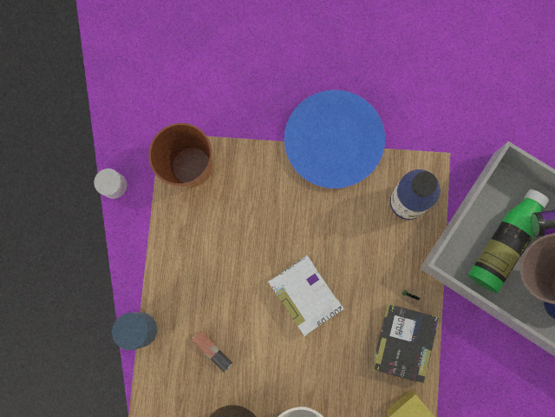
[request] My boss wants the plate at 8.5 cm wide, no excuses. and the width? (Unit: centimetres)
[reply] 14.5 cm
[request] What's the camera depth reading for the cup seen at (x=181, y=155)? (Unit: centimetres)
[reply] 98.8 cm
